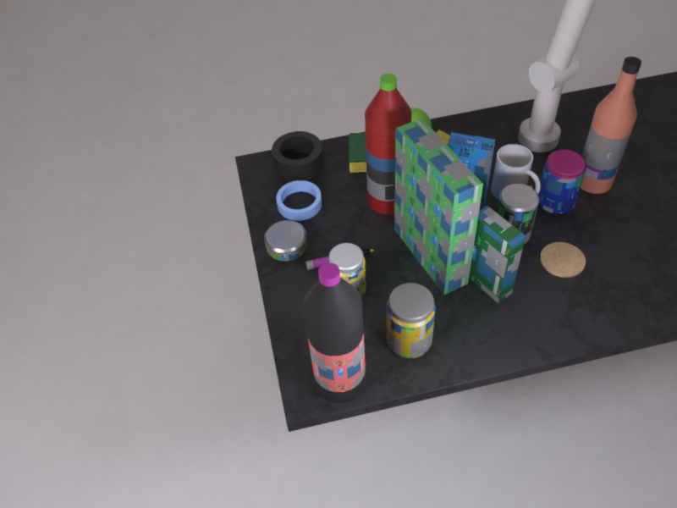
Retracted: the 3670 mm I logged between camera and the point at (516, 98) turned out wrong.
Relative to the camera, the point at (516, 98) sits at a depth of 2664 mm.
